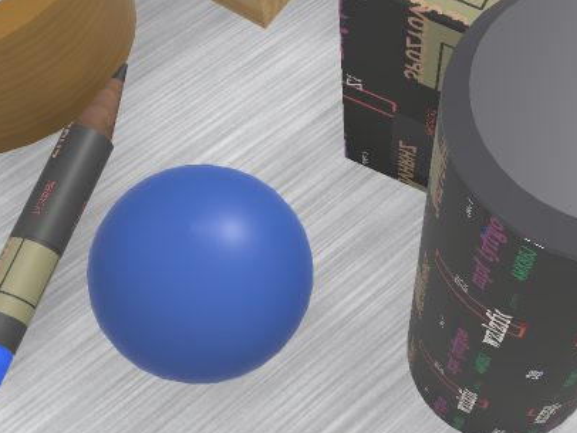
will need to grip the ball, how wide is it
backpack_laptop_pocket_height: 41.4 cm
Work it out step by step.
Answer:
Depth ≈ 22.2 cm
Edges: (87, 274), (311, 274)
Size in pixels = 311 - 87 = 224 px
Focal length ≈ 900 px
Actual size = depth · size in pixels / focal length = 22.2 · 224 / 900 = 5.5 cm
